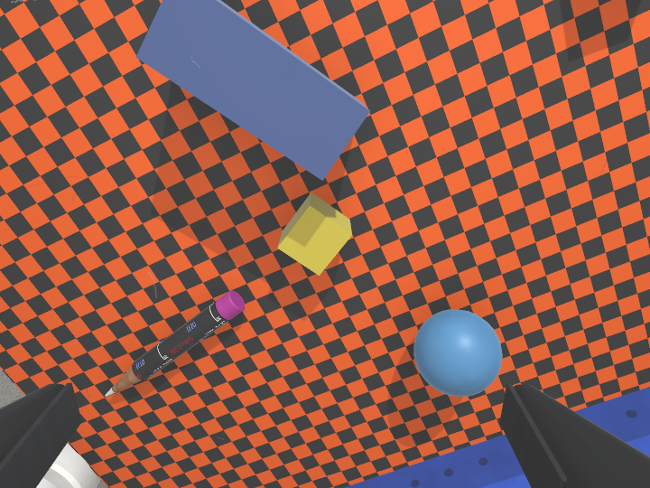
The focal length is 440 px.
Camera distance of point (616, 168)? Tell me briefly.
Looks like 27.8 centimetres.
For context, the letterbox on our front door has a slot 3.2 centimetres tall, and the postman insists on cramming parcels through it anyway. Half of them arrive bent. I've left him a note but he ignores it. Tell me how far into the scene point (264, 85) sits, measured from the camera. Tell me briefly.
It's roughly 20.7 centimetres from the lens.
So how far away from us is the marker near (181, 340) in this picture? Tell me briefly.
The depth is 30.8 centimetres.
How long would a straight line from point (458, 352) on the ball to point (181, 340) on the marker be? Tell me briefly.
18.6 centimetres
